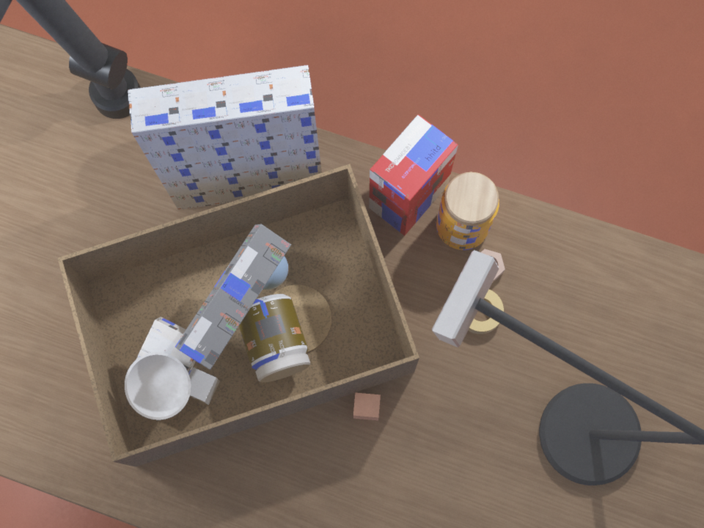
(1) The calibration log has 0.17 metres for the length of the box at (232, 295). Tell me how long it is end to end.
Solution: From what you told me, 0.17 metres.
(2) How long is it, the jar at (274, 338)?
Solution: It's 0.1 metres long.
